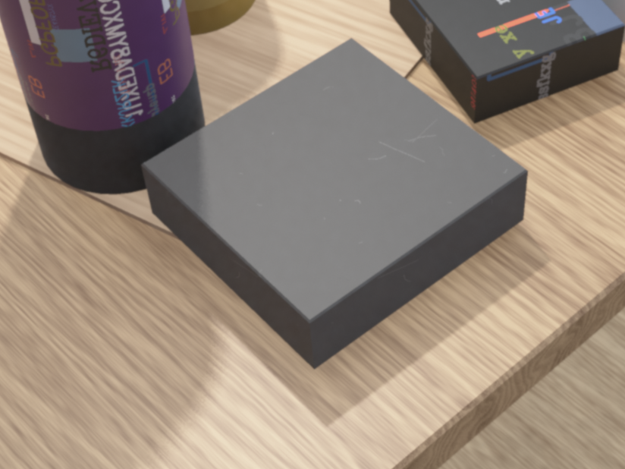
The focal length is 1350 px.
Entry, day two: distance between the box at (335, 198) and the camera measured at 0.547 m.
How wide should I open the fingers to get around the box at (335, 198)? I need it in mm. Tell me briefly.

121 mm

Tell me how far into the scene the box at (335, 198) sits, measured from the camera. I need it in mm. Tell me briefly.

The depth is 547 mm.

